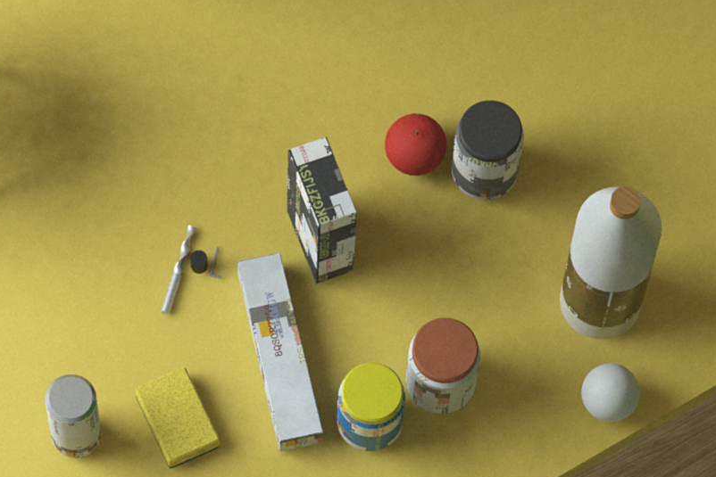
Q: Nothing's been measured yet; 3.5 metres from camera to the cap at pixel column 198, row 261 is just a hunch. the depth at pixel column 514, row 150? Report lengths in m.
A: 4.19
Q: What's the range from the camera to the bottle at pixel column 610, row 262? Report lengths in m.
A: 4.02
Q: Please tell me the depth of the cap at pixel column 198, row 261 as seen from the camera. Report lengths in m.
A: 4.24
